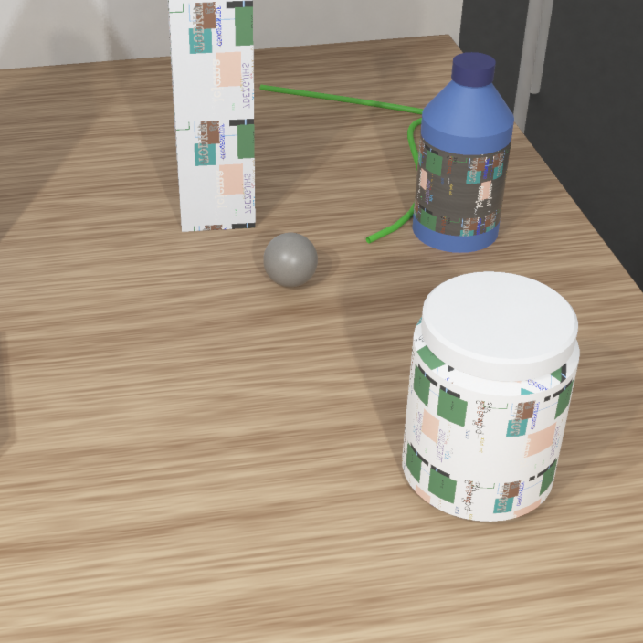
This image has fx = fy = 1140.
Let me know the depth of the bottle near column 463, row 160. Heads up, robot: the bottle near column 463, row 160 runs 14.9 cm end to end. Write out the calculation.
Actual size: about 14.9 cm (as stated)
Opposite edges: (453, 251), (475, 52)
Size in pixels = sqrt((475 - 453)^2 + (251 - 52)^2) = 200 px
Depth = focal length * actual size / size in pixels = 1140 * 14.9 / 200 = 84.9 cm
